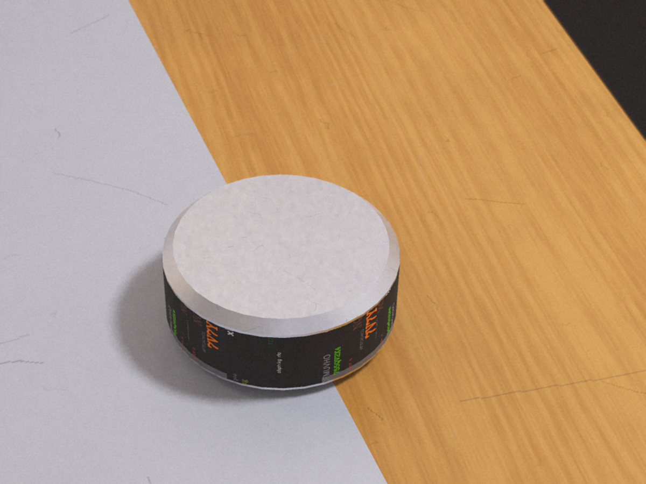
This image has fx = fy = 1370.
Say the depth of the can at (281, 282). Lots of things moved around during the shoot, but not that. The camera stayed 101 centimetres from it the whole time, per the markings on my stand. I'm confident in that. 101 centimetres
